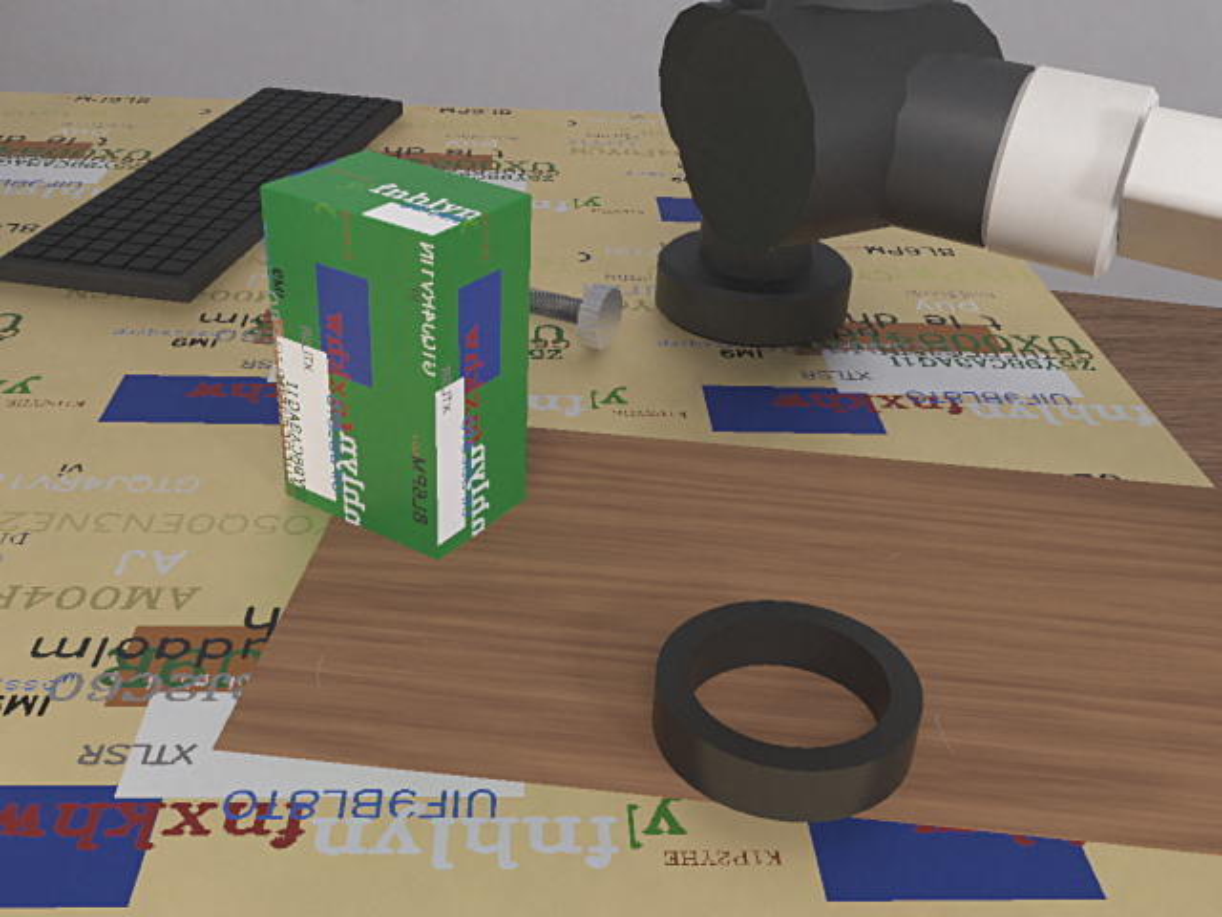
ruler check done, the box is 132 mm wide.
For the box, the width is 132 mm.
